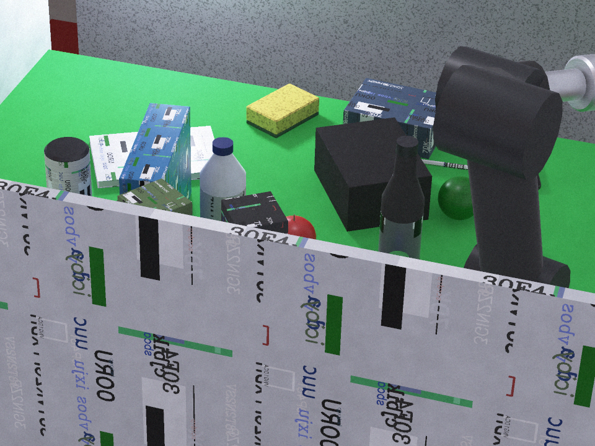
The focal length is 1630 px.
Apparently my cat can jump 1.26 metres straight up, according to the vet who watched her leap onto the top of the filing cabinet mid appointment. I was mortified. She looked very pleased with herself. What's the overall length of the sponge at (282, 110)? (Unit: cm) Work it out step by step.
Depth ≈ 268.6 cm
Opposite edges: (253, 126), (312, 94)
Apparent size = √((312 - 253)² + (126 - 94)²) = 67 px
True size = depth × apparent size / focal length = 268.6 × 67 / 1630 = 11.0 cm
